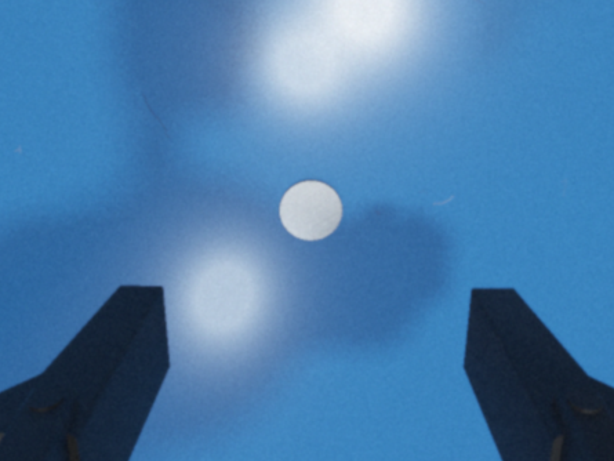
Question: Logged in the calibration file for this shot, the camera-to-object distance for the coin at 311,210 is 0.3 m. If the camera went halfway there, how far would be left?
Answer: 0.15 m

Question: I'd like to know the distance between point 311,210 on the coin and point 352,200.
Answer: ~0.023 m

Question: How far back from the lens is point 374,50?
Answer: ~0.274 m

